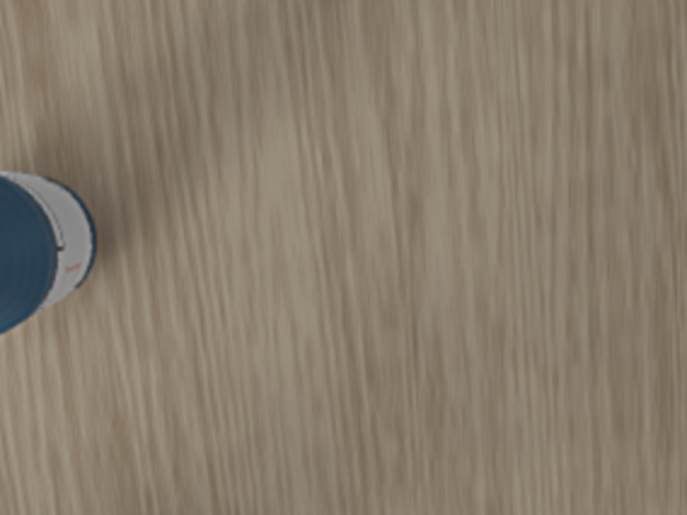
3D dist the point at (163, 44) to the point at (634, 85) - 22.5cm
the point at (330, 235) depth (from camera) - 36.6cm
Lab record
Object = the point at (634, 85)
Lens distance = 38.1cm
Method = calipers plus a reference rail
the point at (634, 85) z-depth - 38.1cm
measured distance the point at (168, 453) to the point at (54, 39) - 20.5cm
